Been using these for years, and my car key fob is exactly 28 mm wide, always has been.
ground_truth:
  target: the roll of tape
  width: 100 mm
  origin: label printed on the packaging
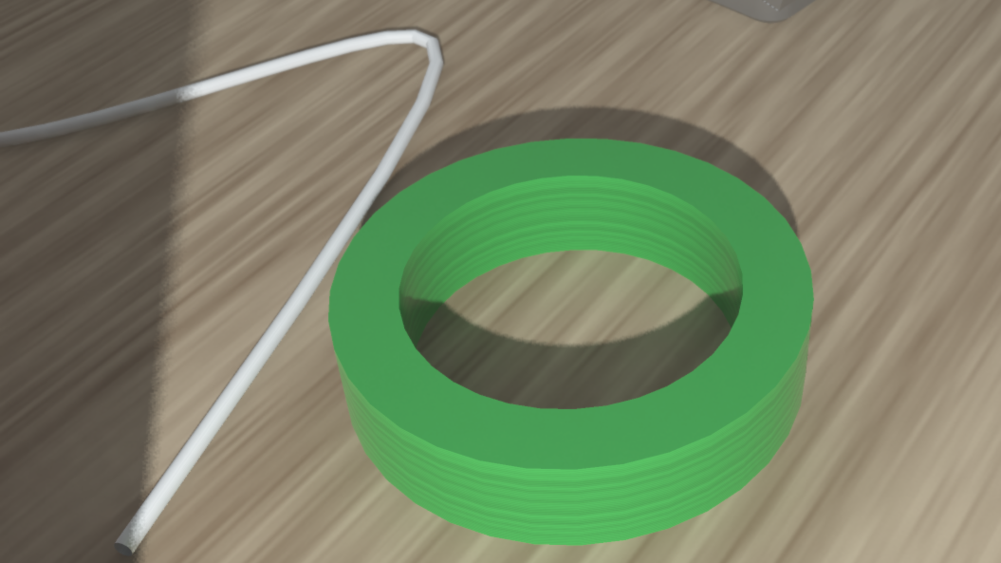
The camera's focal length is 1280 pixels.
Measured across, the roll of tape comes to 100 mm.
